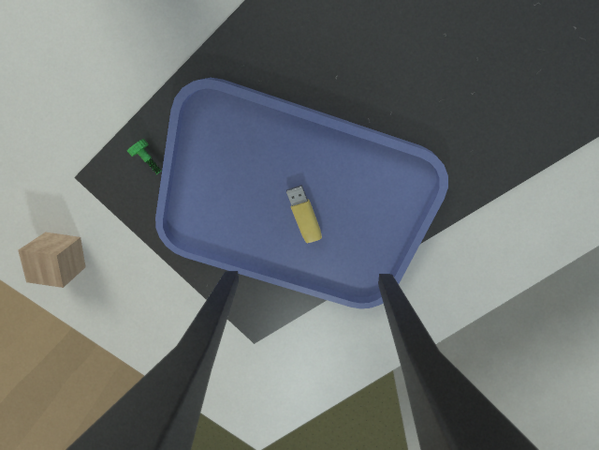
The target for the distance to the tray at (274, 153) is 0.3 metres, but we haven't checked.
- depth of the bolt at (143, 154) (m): 0.26
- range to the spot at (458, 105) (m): 0.24
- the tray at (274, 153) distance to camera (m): 0.26
